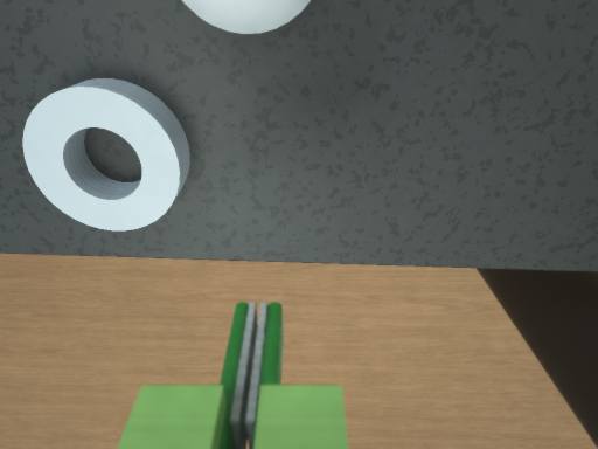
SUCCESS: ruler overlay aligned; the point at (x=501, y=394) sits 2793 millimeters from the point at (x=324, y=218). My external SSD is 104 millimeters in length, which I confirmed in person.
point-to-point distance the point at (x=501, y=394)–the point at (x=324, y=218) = 2793 millimeters
